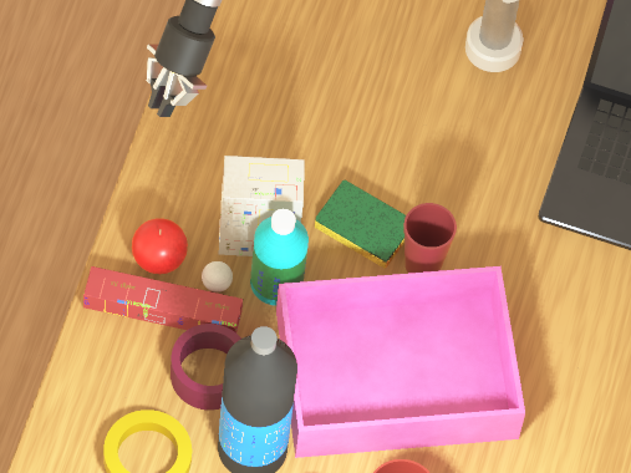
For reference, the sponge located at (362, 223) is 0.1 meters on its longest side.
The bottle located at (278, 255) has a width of 0.06 meters.
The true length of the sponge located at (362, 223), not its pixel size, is 0.1 meters.
